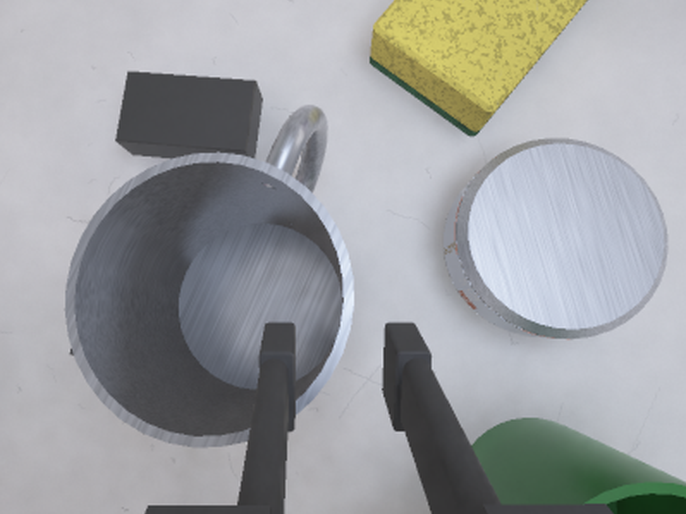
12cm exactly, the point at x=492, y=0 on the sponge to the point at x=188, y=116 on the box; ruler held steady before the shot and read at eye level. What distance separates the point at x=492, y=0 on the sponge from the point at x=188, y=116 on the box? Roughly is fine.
12cm
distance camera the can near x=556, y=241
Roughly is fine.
approximately 17cm
